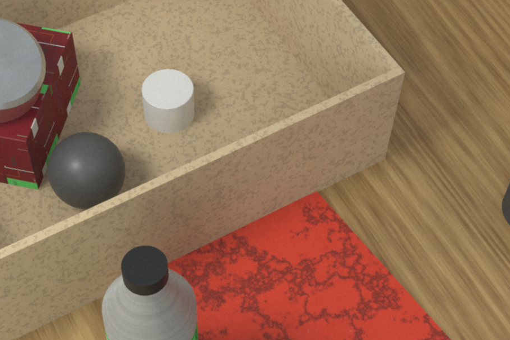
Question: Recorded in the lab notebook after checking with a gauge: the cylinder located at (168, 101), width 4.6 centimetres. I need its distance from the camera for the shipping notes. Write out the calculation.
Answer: True span = 4.6 cm (given)
Endpoints: (142, 102), (193, 100)
Span in the image = √((193 - 142)² + (102 - 100)²) = 51 px
Focal length ≈ 1010 px
Distance from the camera = focal length × true span / span in the image = 1010 × 4.6 / 51 = 91.1 cm
